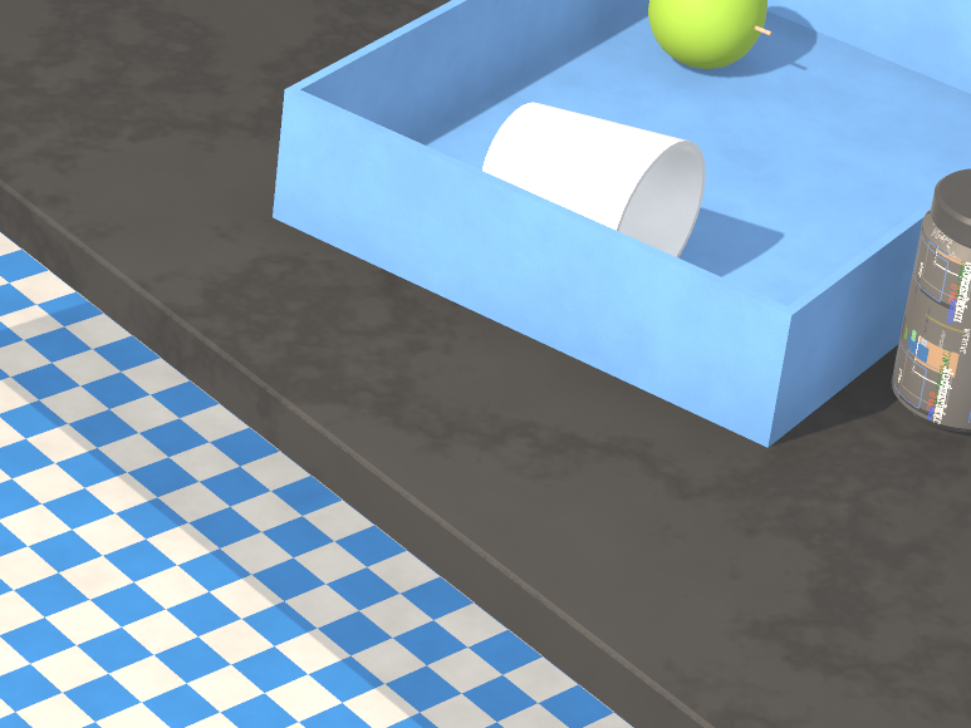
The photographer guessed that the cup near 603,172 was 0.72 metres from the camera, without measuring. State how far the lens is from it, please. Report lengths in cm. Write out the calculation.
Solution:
Actual span ≈ 11.0 cm
Endpoints: (507, 120), (699, 206)
Apparent span = sqrt((699 - 507)^2 + (206 - 120)^2) = 210 px
Focal length ≈ 3610 px
Distance from the camera = focal length * actual span / apparent span = 3610 * 11.0 / 210 = 189.1 cm
